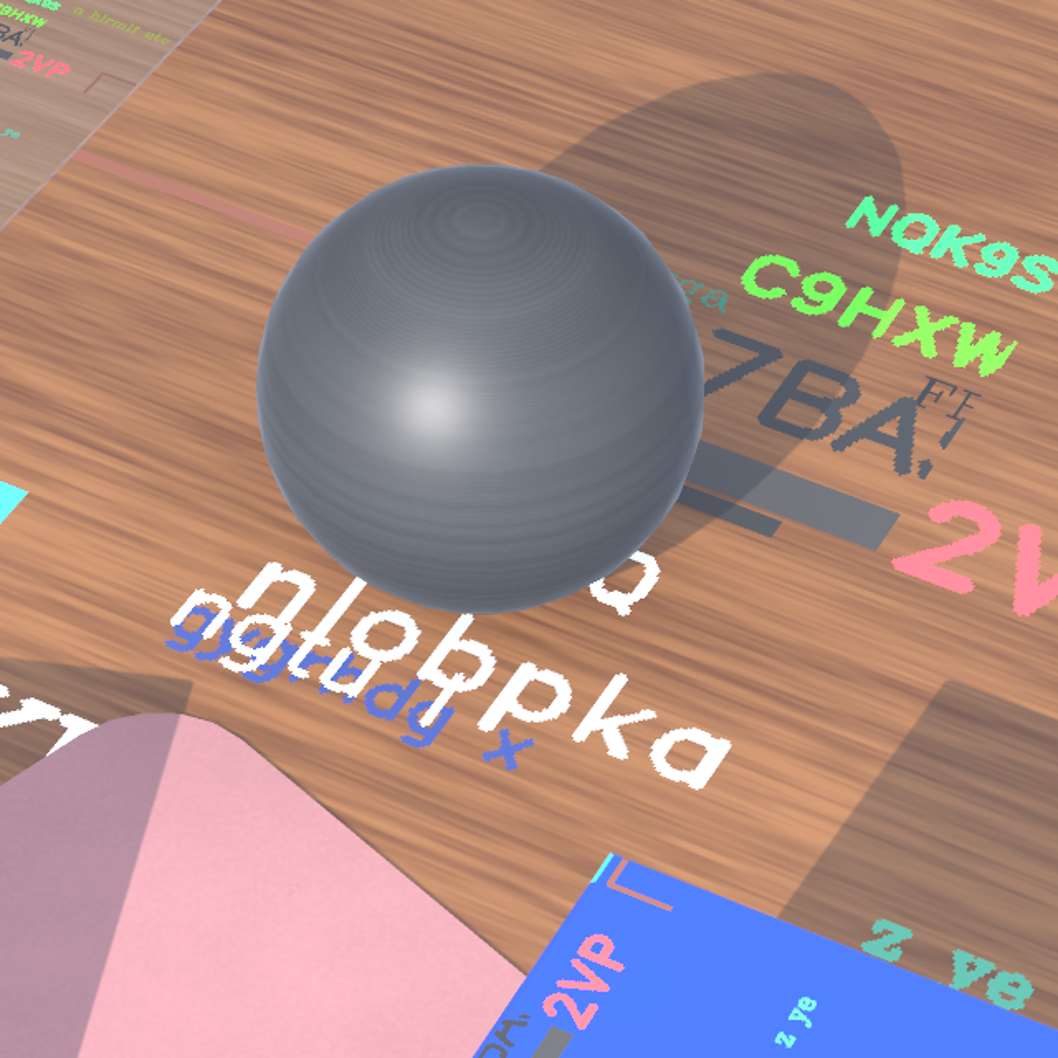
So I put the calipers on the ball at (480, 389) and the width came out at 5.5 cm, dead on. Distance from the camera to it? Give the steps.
True size = 5.5 cm (from the question)
Edges: (257, 389), (703, 389)
Apparent size = 703 - 257 = 446 px
Focal length ≈ 4290 px
Distance = focal length · true size / apparent size = 4290 · 5.5 / 446 = 52.9 cm
